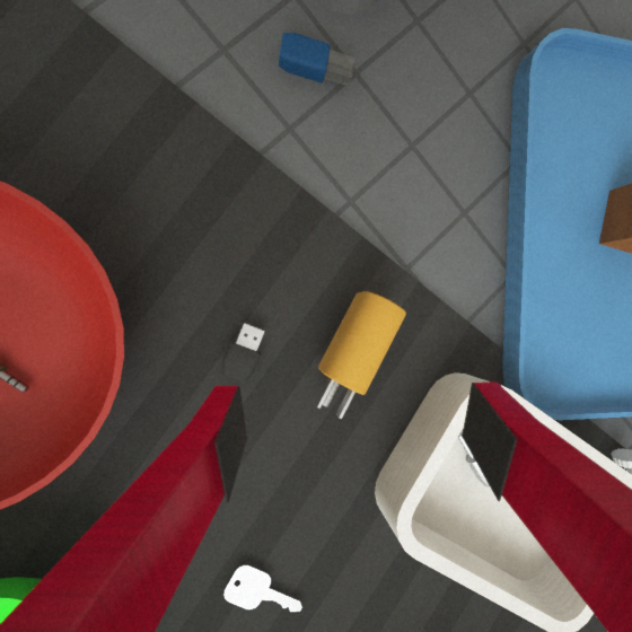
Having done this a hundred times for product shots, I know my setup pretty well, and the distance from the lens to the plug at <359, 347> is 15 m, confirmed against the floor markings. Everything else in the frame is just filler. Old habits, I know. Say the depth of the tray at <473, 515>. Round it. Roughly 20 cm.
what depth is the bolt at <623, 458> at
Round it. Roughly 21 cm.
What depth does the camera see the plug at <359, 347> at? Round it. I think there's been a mix-up: it looks like 15 cm, not 15 m.
